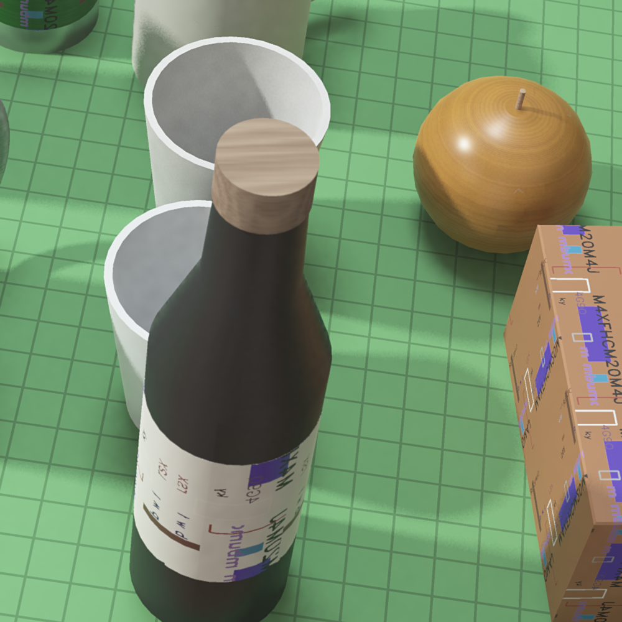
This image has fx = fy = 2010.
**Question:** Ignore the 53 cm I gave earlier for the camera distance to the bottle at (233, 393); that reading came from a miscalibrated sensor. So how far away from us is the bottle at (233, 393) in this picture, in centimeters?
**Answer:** 62.6 centimeters.

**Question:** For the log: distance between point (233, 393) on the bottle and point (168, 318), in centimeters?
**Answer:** 3.2 centimeters.

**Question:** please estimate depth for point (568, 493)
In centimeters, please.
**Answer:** 73.7 centimeters.

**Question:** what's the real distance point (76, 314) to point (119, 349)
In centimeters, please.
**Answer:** 7.4 centimeters.

